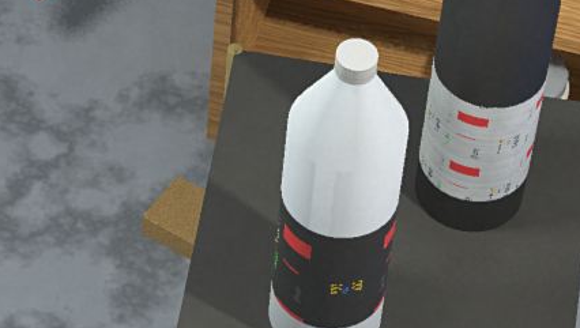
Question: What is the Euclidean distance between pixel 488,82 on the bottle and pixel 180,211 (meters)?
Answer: 0.57

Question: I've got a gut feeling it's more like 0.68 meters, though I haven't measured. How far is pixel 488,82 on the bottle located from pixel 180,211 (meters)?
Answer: 0.57

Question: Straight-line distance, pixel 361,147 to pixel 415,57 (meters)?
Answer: 0.79

